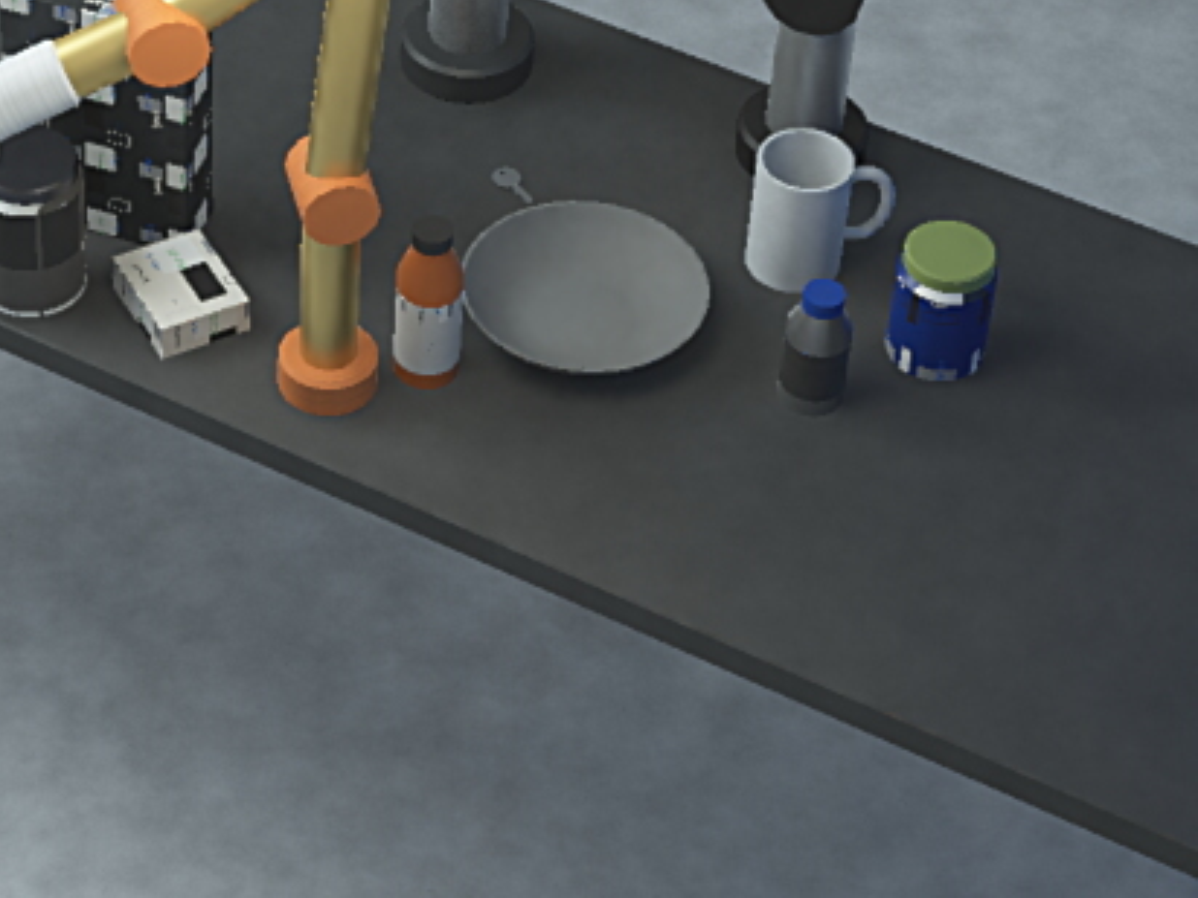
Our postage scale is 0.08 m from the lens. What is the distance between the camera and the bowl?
2.91 m or so.
